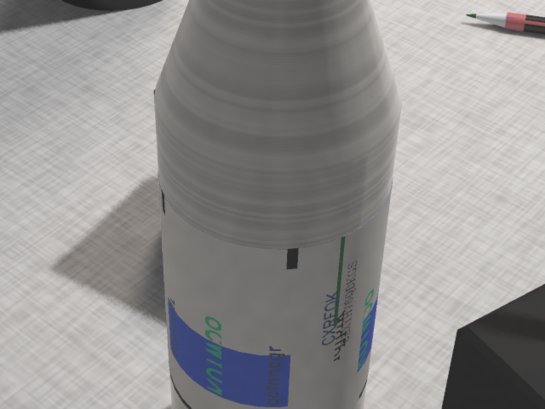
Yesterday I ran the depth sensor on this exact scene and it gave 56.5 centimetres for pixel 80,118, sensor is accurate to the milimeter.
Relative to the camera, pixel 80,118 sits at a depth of 56.5 centimetres.
